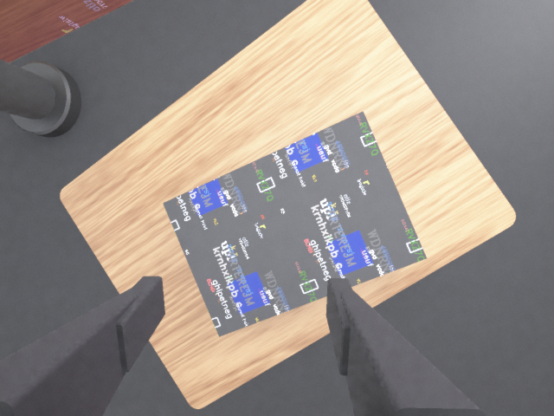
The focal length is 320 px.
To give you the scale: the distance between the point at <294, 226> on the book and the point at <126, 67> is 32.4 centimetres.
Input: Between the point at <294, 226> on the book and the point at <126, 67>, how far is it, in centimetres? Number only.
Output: 32.4
